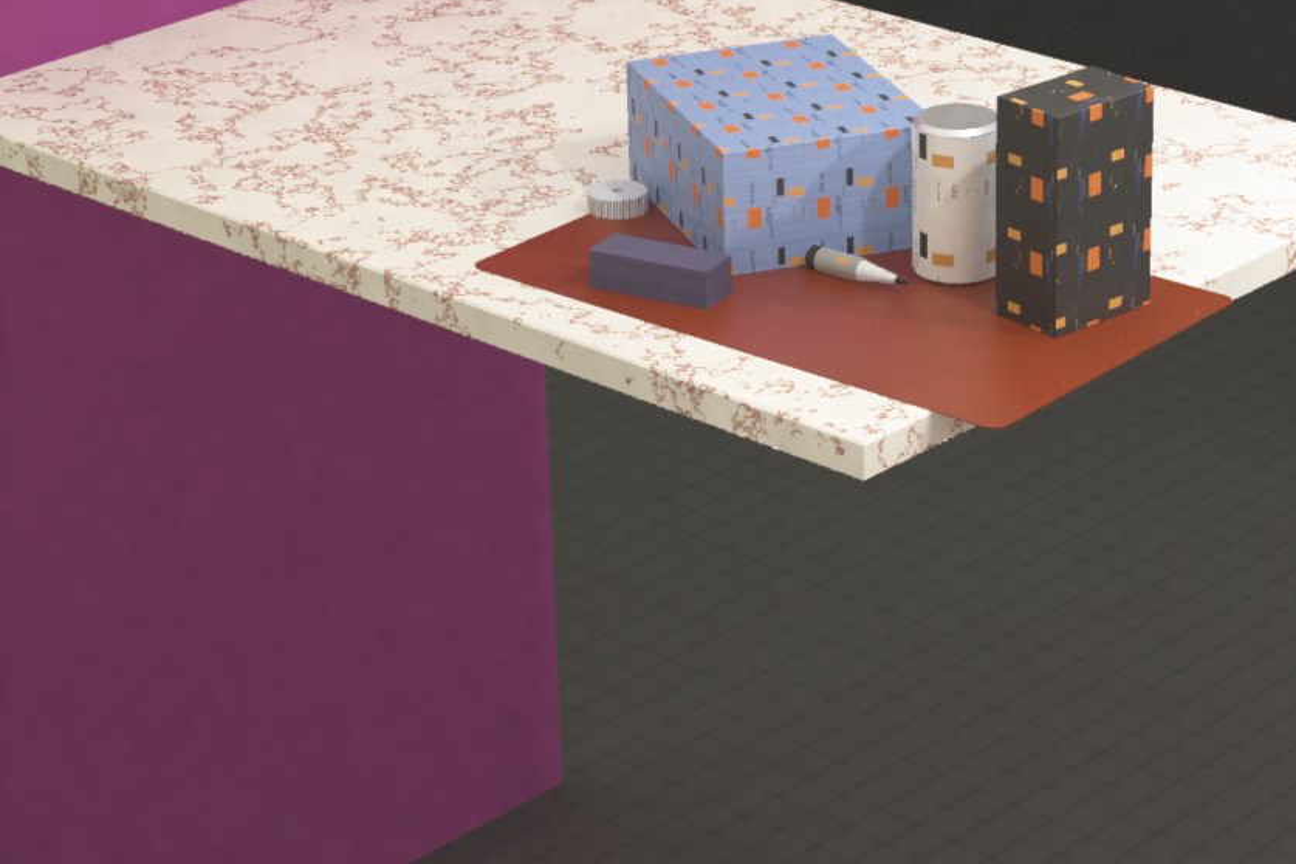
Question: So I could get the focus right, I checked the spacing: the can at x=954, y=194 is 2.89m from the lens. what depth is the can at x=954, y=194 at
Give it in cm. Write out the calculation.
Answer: Depth = 289.0 cm (your figure)
No estimate is needed, so the answer is 289.0 cm.
